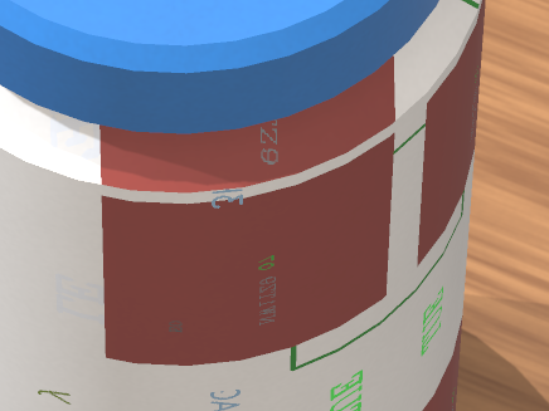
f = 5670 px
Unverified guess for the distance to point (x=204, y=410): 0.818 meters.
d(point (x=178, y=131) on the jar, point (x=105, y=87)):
0.01 meters
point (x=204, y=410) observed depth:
0.624 meters
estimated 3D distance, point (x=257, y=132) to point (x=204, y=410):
0.048 meters
